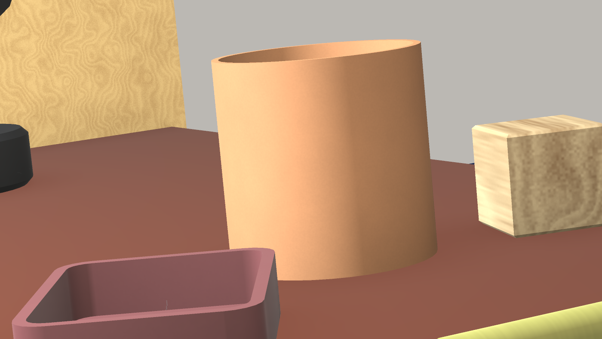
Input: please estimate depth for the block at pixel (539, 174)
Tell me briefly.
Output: Seen from the camera, the block at pixel (539, 174) lies at a depth of 73.3 centimeters.
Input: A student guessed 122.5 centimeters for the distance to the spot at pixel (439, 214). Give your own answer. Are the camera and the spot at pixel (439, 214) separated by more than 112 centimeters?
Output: No.
